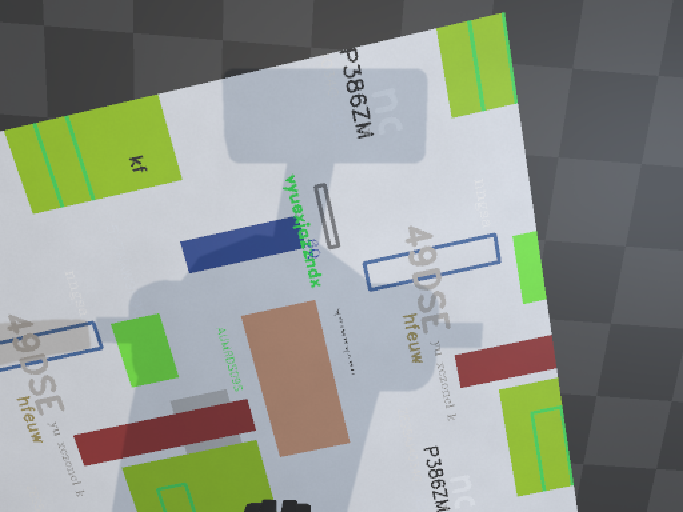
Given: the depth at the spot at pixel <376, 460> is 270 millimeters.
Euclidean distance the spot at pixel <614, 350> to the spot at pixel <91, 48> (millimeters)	294
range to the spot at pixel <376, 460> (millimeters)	270
